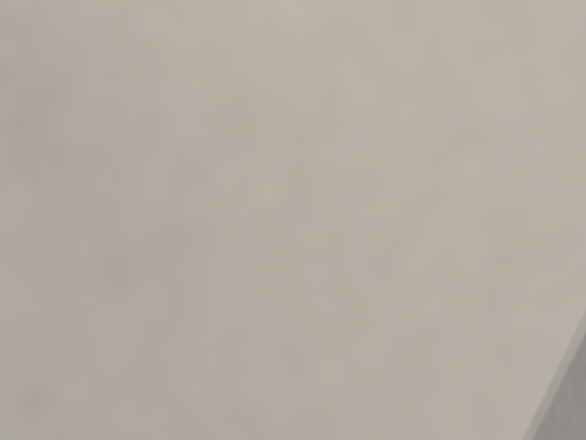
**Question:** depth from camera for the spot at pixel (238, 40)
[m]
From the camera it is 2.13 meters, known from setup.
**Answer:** The stated value is 2.13 meters.

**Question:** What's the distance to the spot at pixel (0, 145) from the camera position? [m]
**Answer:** 2.2 meters.

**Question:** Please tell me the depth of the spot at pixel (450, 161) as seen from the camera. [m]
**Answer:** 2.14 meters.

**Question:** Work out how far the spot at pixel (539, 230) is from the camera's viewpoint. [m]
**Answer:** The camera is 2.15 meters from the spot at pixel (539, 230).

